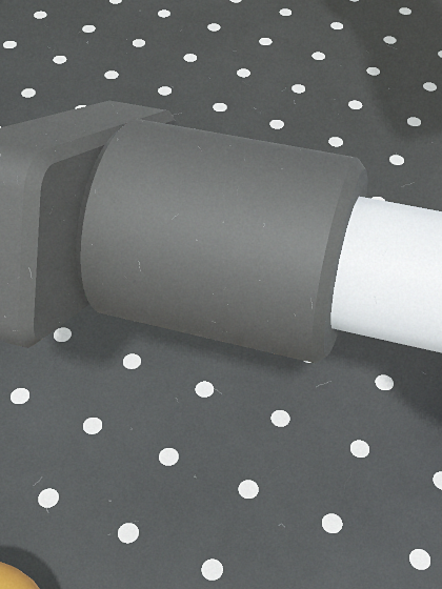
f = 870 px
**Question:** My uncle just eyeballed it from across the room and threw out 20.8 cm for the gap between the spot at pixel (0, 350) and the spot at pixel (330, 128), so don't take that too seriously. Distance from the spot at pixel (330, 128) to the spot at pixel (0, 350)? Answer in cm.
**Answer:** The straight-line distance between the spot at pixel (0, 350) and the spot at pixel (330, 128) is 26.6 cm.

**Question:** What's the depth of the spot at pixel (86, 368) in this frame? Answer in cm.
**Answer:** The z-distance from the camera to the spot at pixel (86, 368) is 46 cm.

